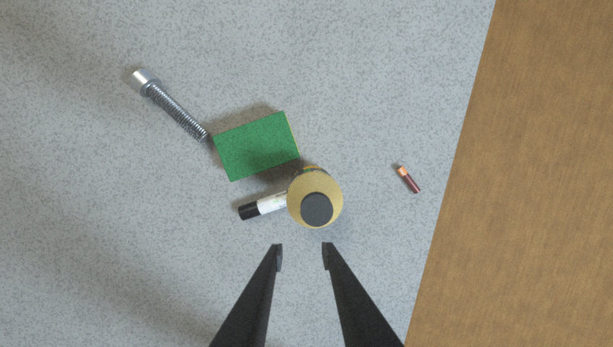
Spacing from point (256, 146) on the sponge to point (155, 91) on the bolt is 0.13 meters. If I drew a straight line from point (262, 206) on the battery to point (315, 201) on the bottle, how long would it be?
0.113 meters
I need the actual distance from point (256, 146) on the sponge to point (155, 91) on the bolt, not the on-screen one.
0.13 meters
